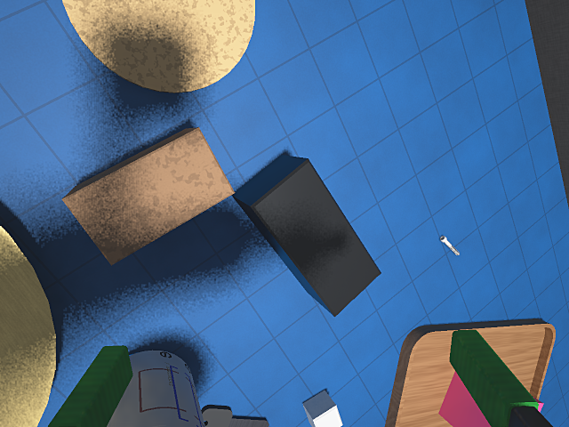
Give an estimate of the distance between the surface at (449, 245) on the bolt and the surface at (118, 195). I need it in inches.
I get 9.5 inches.
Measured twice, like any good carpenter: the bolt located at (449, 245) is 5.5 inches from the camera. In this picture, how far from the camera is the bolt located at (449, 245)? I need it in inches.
That's 5.5 inches.
